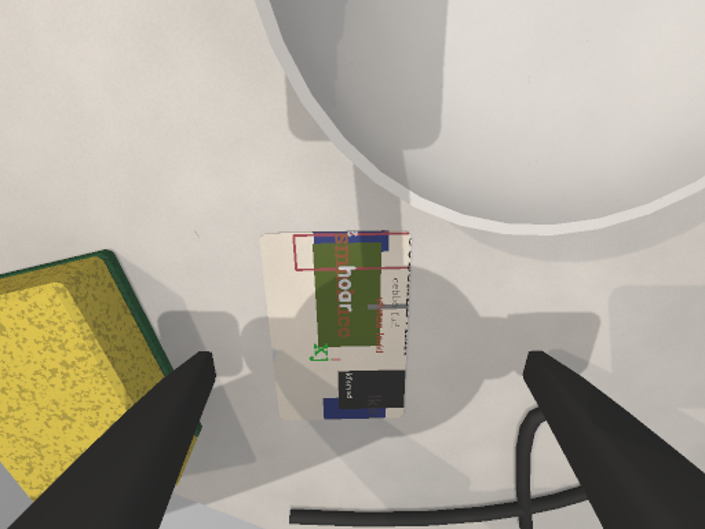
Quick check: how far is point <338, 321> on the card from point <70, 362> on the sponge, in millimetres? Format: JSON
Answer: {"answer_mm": 89}
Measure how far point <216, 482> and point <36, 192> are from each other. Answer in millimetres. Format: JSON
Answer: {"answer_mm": 146}
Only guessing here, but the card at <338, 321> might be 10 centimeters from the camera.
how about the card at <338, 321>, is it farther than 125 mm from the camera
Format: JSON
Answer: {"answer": true}
